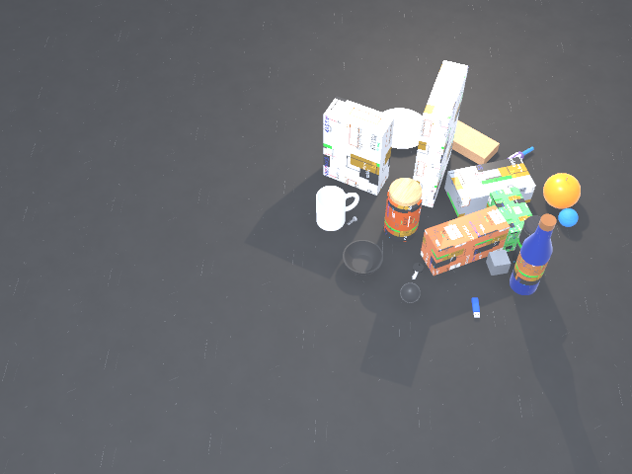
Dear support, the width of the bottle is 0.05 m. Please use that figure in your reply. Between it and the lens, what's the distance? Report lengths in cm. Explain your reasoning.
Actual size ≈ 5.0 cm, as given
Opposite edges: (521, 249), (548, 259)
Apparent size = √((548 - 521)² + (259 - 249)²) = 29 px
Focal length ≈ 770 px
Distance from the camera = focal length · actual size / apparent size = 770 · 5.0 / 29 = 132.8 cm
